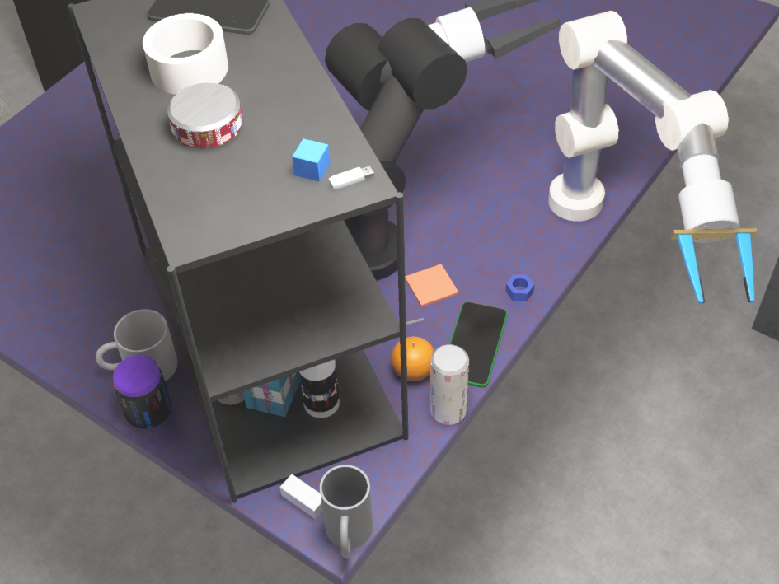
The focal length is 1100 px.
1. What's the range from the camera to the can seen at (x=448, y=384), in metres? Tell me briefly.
Depth: 1.53 meters.
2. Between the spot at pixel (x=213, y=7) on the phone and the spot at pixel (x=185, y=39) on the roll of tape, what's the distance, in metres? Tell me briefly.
Just about 0.08 meters.
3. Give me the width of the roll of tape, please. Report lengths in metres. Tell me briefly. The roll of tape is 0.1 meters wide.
0.1 meters
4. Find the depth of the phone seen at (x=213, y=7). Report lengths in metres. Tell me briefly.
The depth is 1.52 meters.
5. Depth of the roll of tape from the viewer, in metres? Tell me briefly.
That's 1.46 meters.
